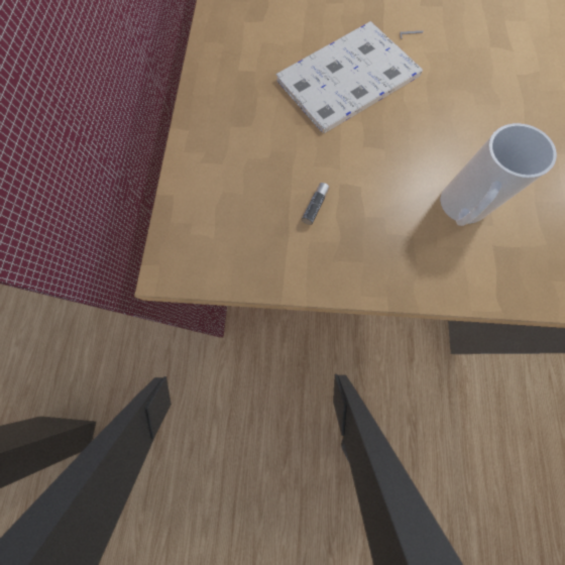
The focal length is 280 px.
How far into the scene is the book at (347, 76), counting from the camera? about 0.48 m
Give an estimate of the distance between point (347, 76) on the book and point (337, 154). about 0.152 m
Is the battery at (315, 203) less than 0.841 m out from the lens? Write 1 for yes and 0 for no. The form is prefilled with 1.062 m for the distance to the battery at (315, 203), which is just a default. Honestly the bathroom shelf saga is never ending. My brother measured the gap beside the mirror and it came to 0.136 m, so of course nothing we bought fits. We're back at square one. 1
